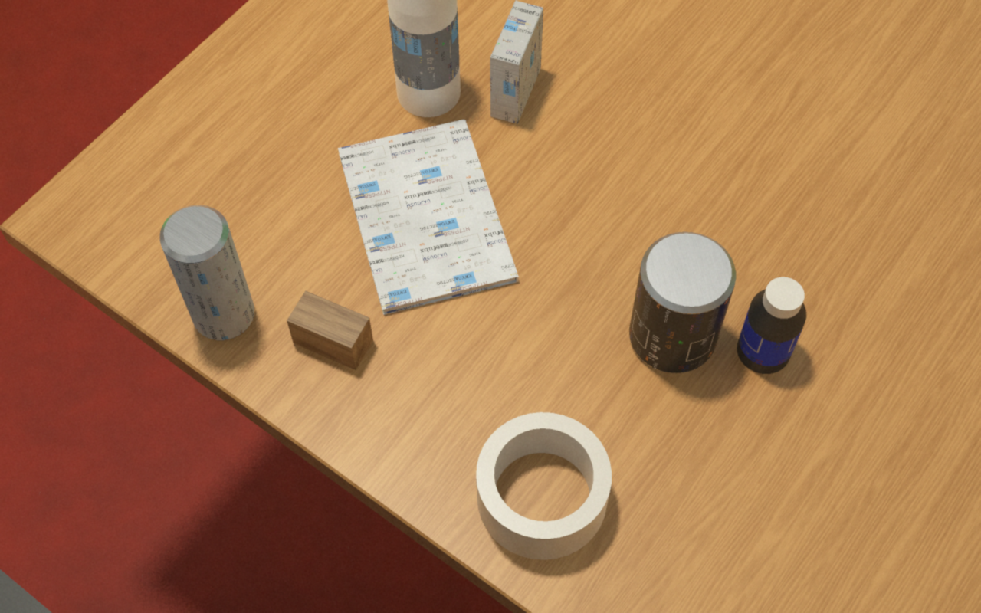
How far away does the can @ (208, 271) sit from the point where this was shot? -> It's roughly 40.4 inches from the lens.
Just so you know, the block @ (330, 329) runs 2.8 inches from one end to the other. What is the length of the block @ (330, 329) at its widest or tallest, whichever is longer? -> It's 2.8 inches long.
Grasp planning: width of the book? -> 4.8 inches wide.
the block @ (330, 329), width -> 1.8 inches wide.
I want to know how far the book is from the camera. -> 47.4 inches.
